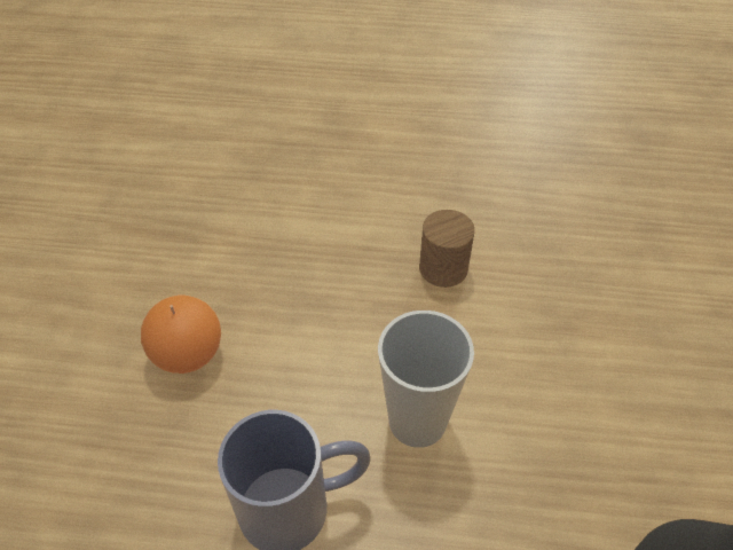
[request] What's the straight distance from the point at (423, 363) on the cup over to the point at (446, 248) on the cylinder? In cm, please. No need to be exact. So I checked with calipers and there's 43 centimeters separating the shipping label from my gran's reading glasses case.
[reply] 12 centimeters
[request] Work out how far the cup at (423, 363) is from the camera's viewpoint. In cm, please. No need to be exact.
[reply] 60 centimeters
